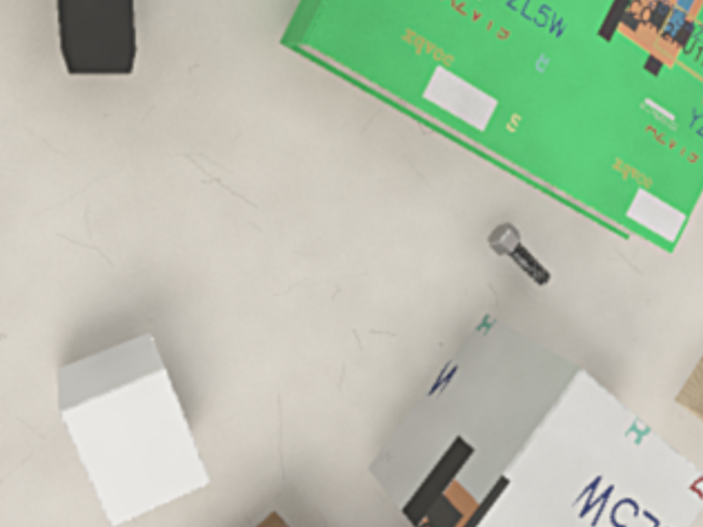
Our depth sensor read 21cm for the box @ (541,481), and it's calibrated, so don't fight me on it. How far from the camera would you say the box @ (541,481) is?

21cm

